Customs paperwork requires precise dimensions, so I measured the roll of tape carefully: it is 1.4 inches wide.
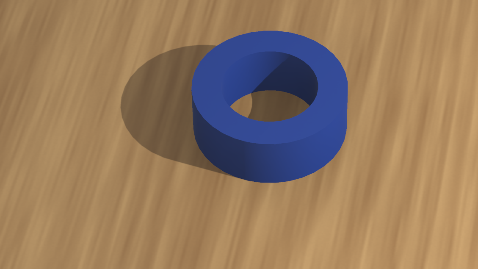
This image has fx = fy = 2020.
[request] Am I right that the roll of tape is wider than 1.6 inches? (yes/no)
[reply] no
